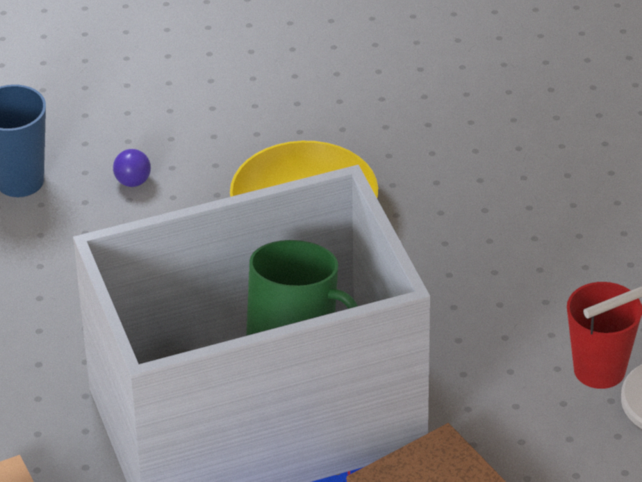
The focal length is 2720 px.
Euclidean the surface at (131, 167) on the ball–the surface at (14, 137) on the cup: 0.14 m.
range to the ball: 3.03 m.
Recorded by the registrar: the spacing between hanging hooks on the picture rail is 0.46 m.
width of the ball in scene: 0.04 m.
